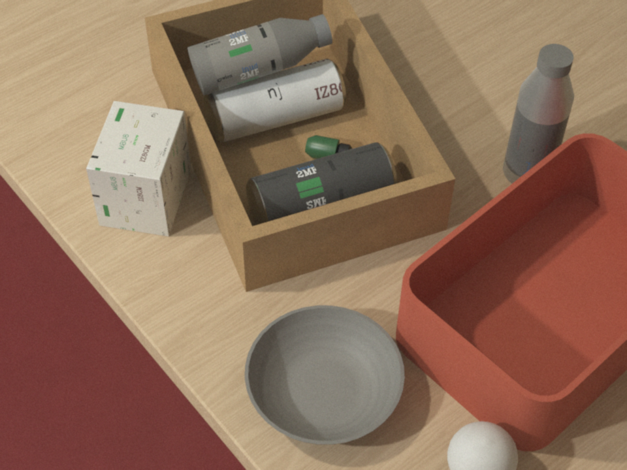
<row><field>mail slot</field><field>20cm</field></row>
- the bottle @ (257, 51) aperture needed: 5cm
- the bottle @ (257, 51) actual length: 14cm
